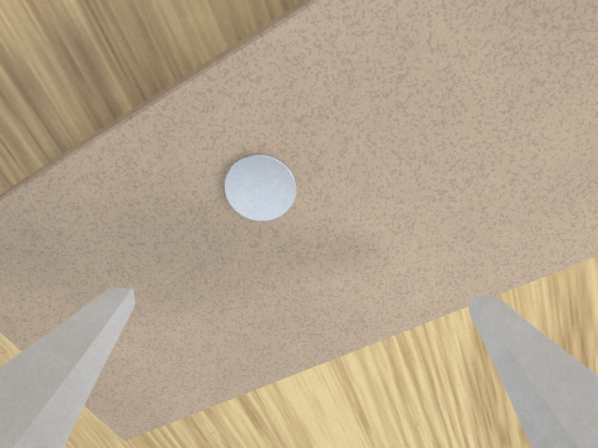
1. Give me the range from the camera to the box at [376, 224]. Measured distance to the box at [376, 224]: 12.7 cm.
12.7 cm
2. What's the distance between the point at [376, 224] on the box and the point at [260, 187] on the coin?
about 3.5 cm
